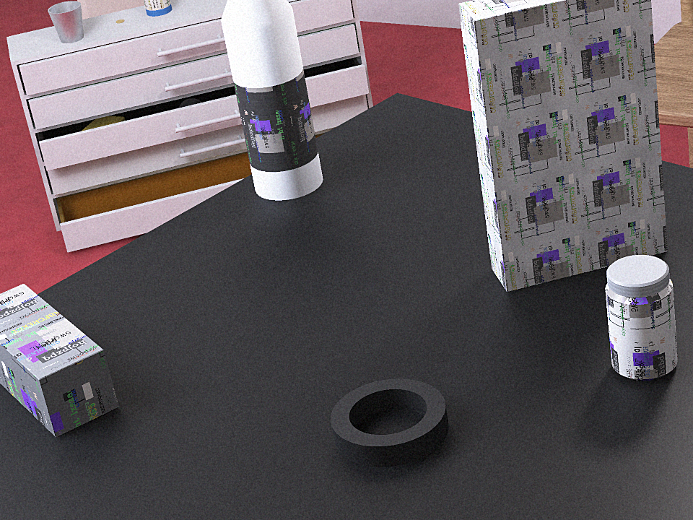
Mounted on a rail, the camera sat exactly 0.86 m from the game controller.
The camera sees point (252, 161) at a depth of 2.06 m.
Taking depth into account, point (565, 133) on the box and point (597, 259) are 0.16 m apart.
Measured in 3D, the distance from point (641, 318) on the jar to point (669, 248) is 0.27 m.
